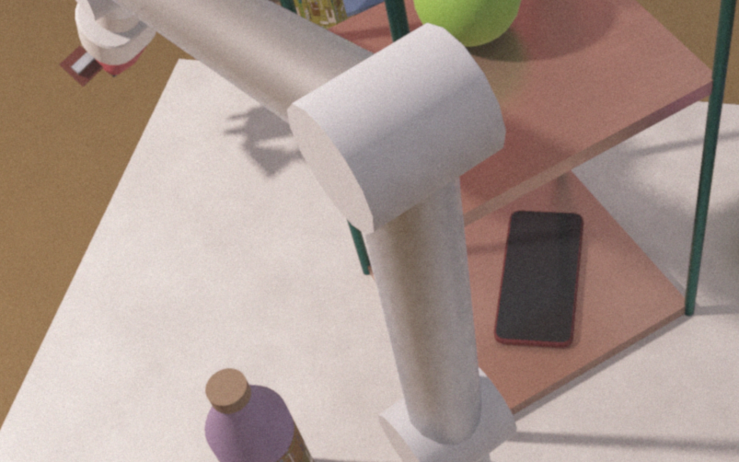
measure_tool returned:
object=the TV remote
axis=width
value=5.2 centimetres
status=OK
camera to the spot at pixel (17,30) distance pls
239.2 centimetres
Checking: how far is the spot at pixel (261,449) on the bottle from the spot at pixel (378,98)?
42.4 centimetres
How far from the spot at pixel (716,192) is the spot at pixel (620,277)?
14.3 centimetres
